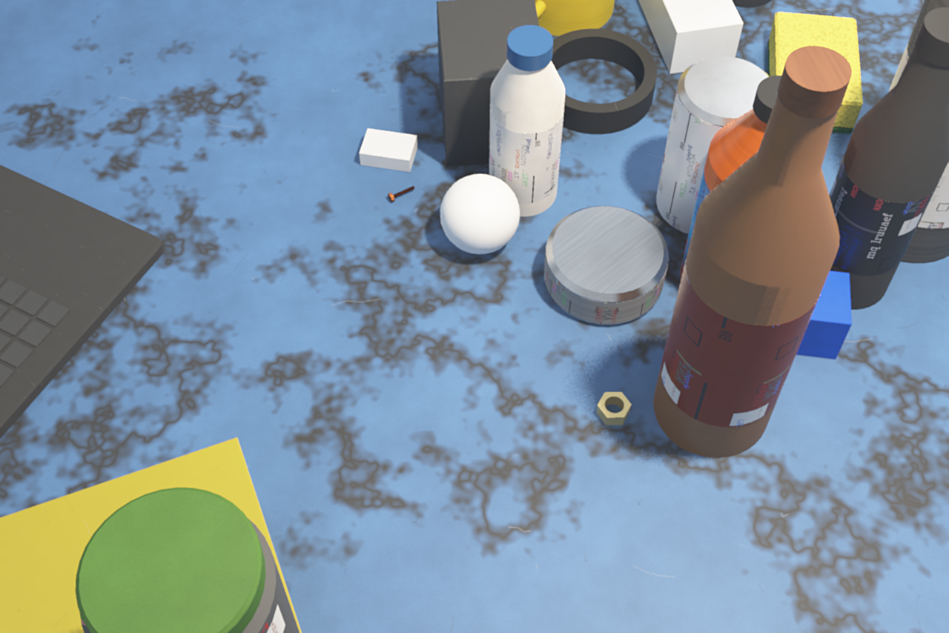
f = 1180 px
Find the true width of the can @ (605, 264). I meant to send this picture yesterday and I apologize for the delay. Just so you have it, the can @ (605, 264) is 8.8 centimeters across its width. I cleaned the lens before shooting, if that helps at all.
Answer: 8.8 centimeters.
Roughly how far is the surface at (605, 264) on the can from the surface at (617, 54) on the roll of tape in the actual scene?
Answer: Approximately 25.5 centimeters.
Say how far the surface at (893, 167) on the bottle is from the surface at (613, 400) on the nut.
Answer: Approximately 24.3 centimeters.
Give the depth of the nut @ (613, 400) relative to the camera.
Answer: Approximately 83.1 centimeters.
